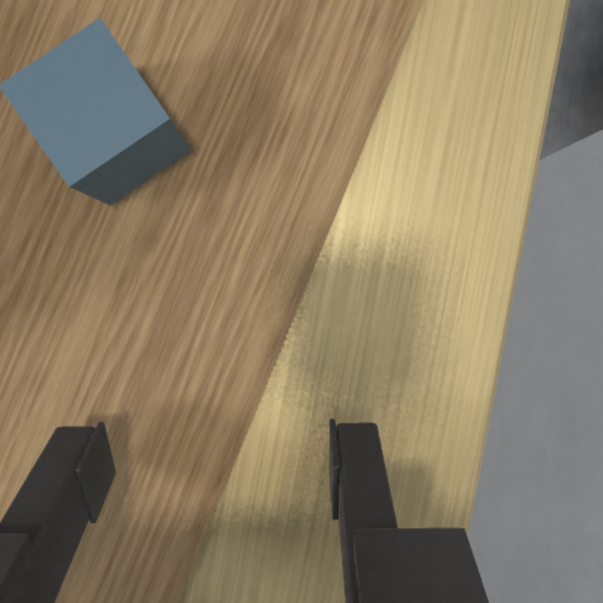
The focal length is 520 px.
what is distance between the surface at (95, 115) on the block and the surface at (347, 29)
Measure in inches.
~2.9 in
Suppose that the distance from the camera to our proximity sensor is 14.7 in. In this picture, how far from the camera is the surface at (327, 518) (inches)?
~5.8 in
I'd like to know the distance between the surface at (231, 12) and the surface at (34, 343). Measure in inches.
~4.1 in
